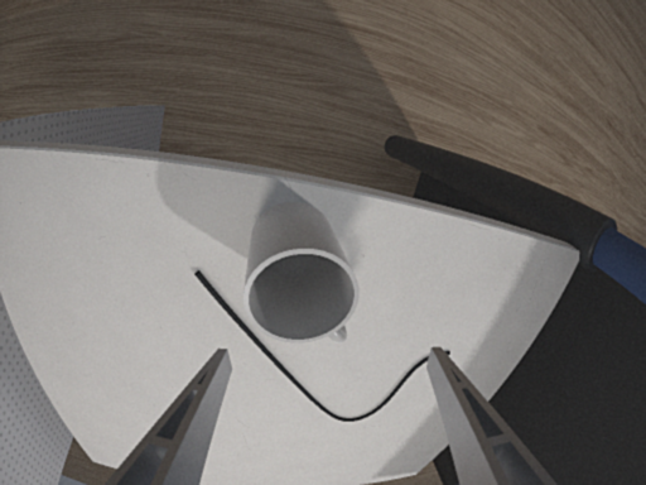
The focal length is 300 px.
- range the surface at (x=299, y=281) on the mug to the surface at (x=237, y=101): 906 mm
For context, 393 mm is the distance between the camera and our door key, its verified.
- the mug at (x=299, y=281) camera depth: 249 mm
